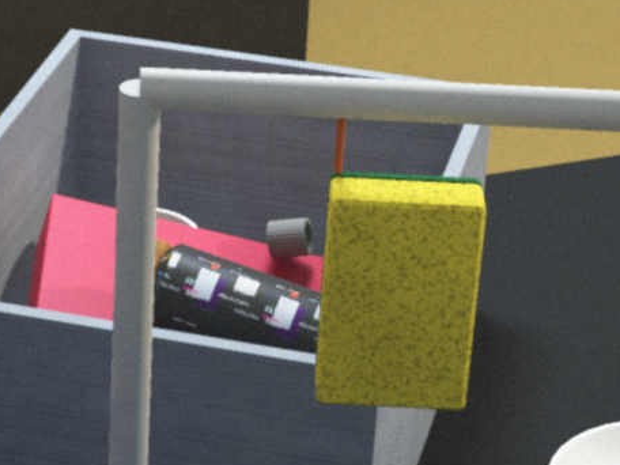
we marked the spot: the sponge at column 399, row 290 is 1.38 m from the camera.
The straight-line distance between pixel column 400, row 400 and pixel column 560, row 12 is 3.52 m.
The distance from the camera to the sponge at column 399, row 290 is 1.38 m.
